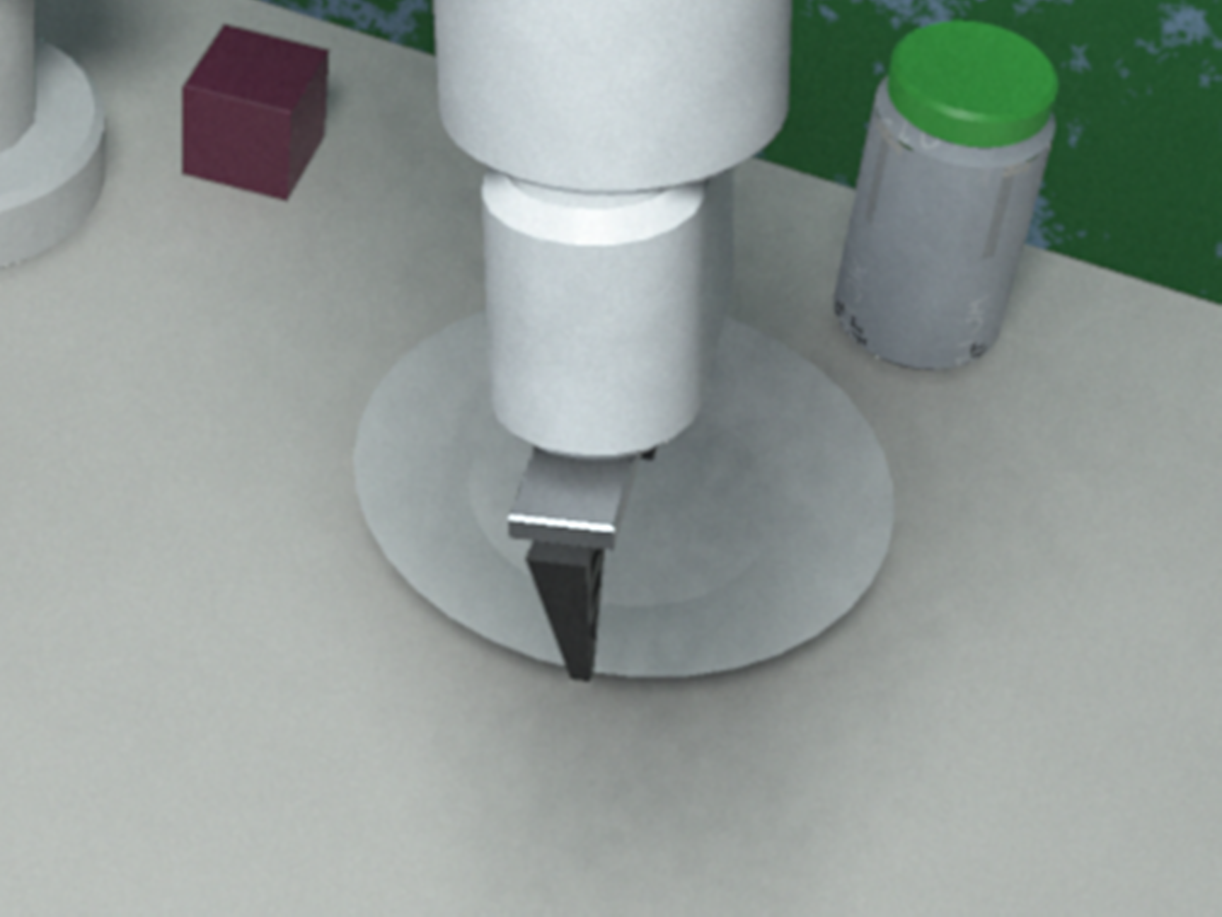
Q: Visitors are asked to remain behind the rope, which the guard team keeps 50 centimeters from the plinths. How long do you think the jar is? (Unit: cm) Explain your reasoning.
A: Depth ≈ 105.3 cm
Endpoints: (898, 365), (988, 26)
Size in the image = √((988 − 898)² + (365 − 26)²) = 351 px
Focal length ≈ 2870 px
Real size = depth × size in the image ÷ focal length = 105.3 × 351 ÷ 2870 = 12.9 cm
